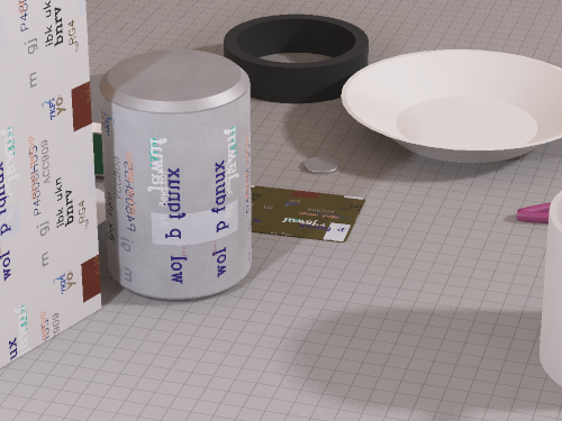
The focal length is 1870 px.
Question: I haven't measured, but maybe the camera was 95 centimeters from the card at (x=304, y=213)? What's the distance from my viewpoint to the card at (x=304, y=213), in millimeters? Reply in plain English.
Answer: The distance from the camera to the card at (x=304, y=213) is 1022 millimetres.

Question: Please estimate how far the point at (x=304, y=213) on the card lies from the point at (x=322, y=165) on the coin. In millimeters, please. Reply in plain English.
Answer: The segment joining the point at (x=304, y=213) on the card and the point at (x=322, y=165) on the coin has a length of 60 millimetres.

